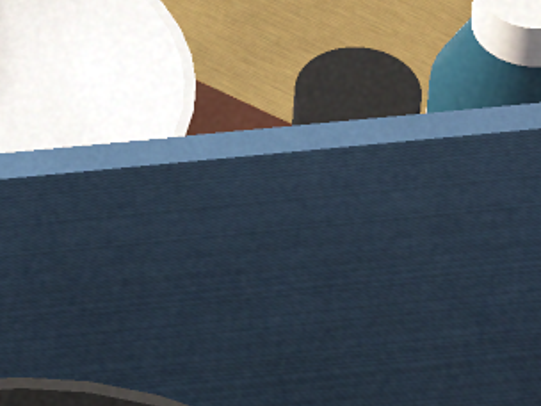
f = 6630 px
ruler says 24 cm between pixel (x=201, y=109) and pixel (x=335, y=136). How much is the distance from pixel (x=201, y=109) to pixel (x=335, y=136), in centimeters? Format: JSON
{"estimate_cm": 24}
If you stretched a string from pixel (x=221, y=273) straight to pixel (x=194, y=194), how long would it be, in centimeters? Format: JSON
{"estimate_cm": 3}
